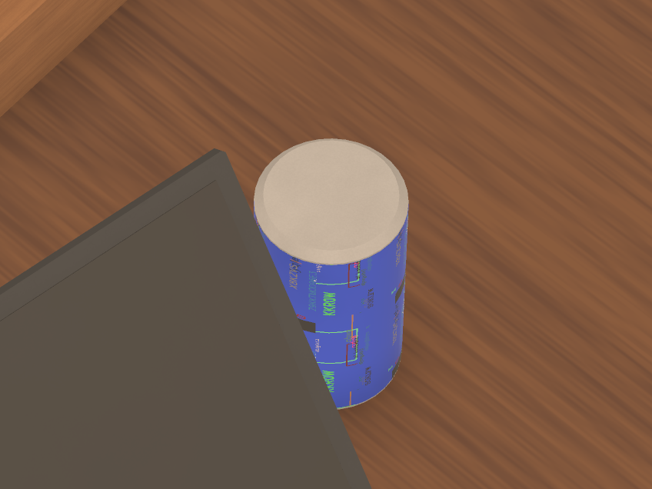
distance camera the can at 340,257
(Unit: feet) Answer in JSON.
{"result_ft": 4.9}
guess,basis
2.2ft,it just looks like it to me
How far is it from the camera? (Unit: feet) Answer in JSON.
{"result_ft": 4.9}
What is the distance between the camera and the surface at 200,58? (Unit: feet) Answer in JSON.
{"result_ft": 5.6}
